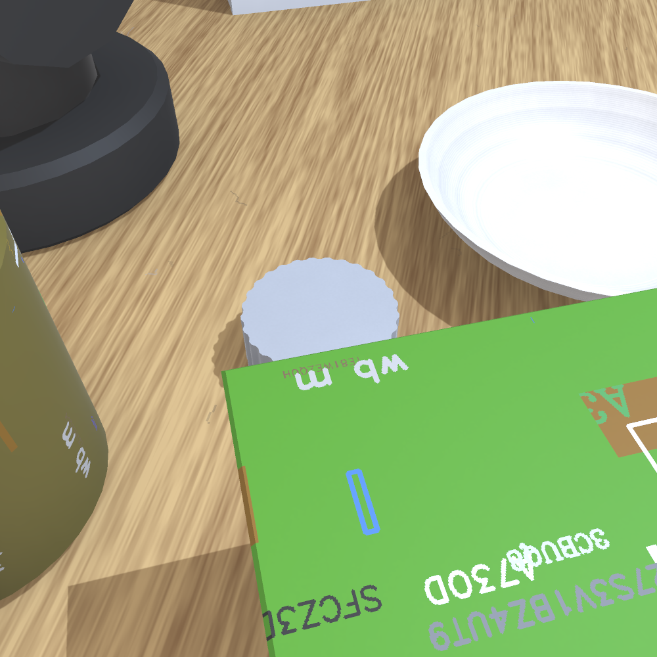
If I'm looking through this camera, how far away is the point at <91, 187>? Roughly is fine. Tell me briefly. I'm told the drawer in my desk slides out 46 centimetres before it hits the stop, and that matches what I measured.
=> It's 24 centimetres away.
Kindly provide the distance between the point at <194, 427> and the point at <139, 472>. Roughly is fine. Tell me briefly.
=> ~2 centimetres
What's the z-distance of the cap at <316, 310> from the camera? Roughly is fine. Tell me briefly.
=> That's 20 centimetres.
